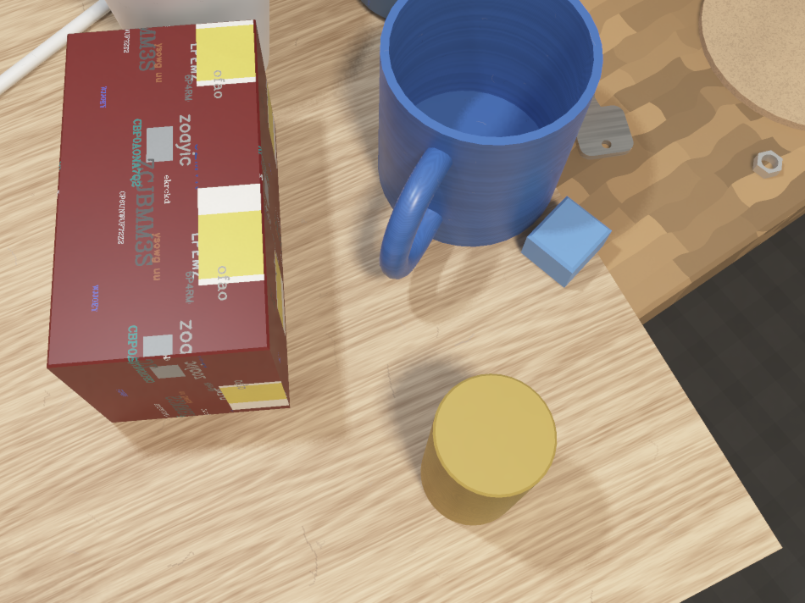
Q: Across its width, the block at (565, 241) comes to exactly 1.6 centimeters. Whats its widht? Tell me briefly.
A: The block at (565, 241) has a width of 1.6 centimeters.
